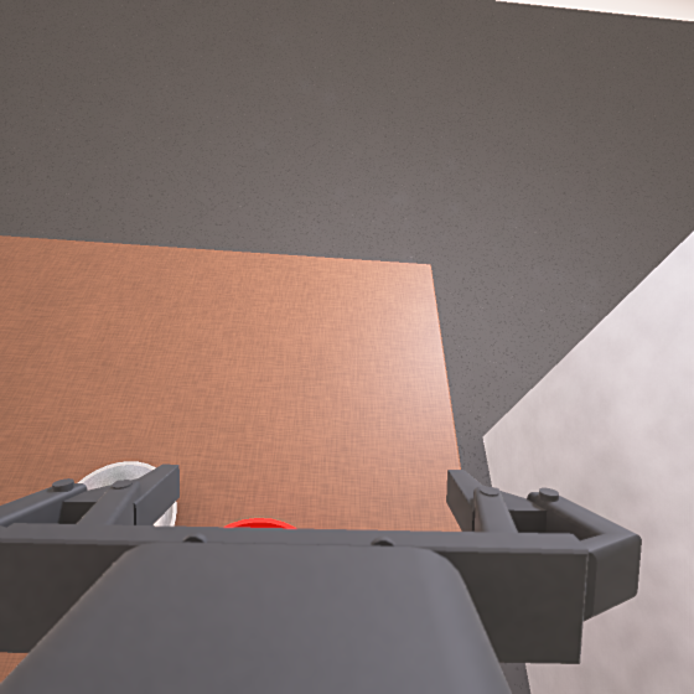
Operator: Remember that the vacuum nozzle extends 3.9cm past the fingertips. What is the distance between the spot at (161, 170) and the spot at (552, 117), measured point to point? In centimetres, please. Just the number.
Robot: 217.7
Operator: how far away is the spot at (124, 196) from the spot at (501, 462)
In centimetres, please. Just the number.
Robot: 170.7
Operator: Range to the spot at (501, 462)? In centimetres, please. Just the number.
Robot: 99.3
